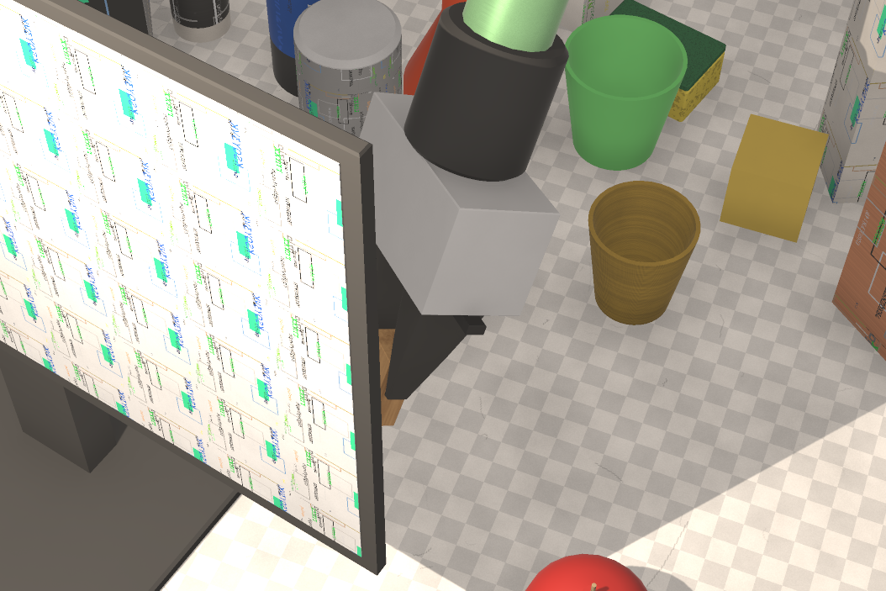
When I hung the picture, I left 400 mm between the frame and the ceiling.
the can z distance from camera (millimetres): 1048
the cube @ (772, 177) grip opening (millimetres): 55
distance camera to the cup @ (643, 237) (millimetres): 1053
